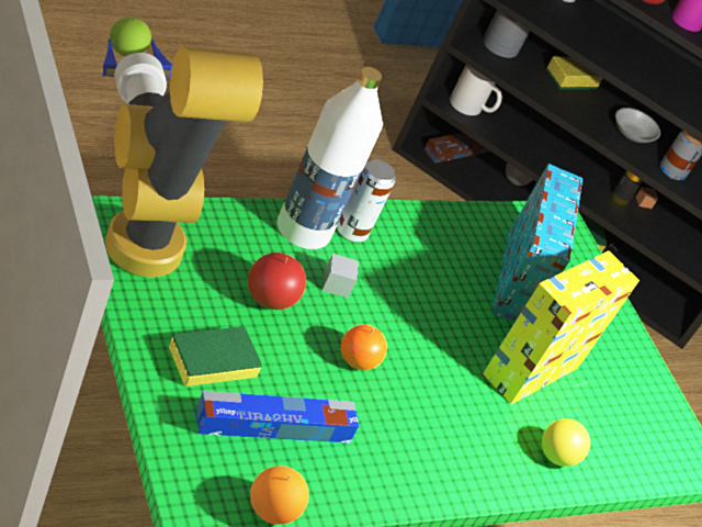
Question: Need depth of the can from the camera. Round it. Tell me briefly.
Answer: The camera is separated from the can by 2.1 metres.

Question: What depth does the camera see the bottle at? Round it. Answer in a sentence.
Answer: The z-distance from the camera to the bottle is 2 metres.

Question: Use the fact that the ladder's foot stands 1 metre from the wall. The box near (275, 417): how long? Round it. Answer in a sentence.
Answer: The overall length of the box near (275, 417) works out to 0.2 metres.

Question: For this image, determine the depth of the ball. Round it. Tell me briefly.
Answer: The ball is at a depth of 1.9 metres.

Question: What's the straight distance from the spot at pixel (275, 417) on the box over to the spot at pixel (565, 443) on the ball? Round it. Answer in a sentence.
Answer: Measured point to point, the spot at pixel (275, 417) on the box and the spot at pixel (565, 443) on the ball are 0.4 metres apart.

